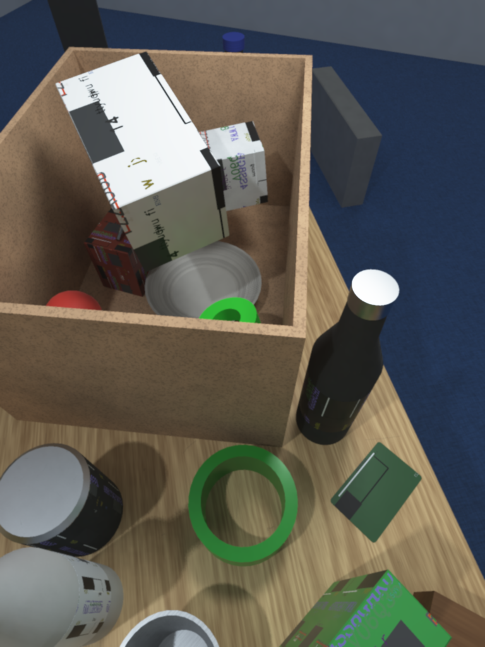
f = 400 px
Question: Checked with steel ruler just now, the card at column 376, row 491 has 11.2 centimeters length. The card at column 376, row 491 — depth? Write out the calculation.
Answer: Real span ≈ 11.2 cm (given)
Opposite edges: (351, 522), (402, 460)
Span in pixels = √((402 − 351)² + (522 − 460)²) = 80 px
Depth = focal length × real span ÷ span in pixels = 400 × 11.2 ÷ 80 = 56.0 cm
